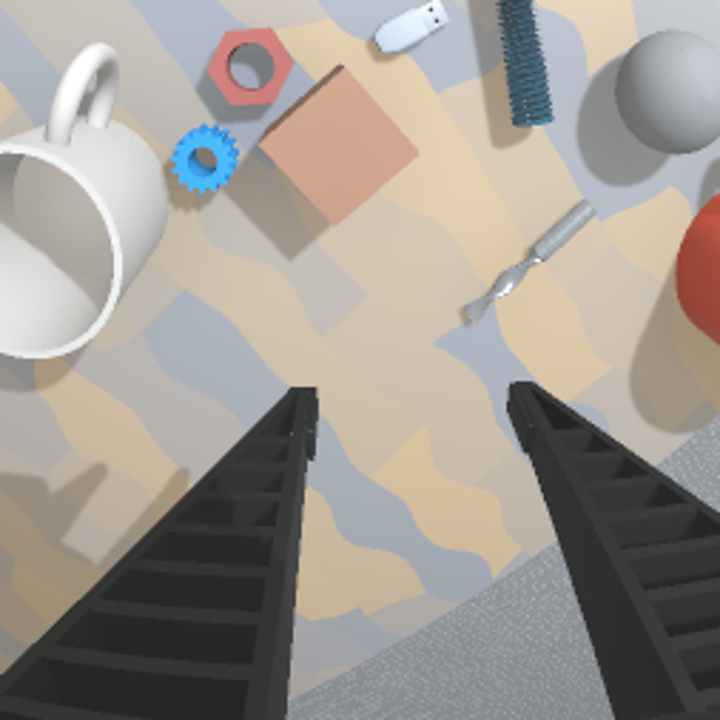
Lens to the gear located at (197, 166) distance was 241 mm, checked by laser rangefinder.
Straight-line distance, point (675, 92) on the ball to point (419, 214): 108 mm.
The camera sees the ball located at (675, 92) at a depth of 205 mm.
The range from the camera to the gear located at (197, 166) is 241 mm.
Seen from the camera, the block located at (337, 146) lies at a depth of 212 mm.
